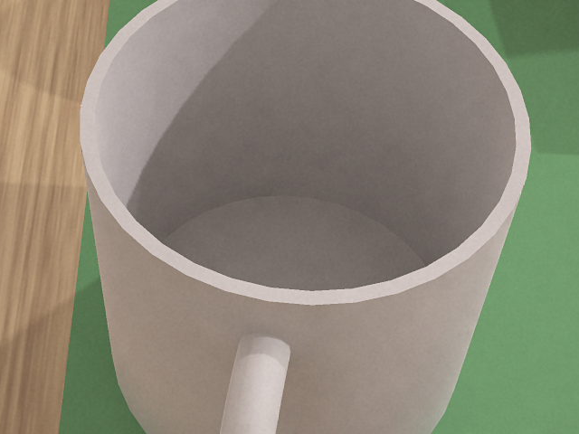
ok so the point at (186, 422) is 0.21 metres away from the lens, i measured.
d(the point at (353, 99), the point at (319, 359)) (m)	0.071
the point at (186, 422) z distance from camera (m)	0.21
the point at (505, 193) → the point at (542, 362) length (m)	0.074
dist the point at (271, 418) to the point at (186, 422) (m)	0.046
